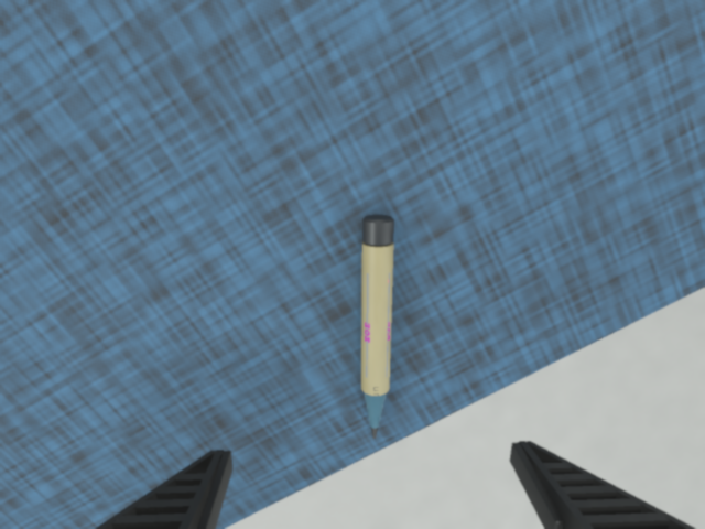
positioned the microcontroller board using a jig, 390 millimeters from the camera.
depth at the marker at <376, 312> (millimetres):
183
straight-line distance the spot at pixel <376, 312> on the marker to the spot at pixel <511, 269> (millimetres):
66
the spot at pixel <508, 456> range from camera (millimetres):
1268
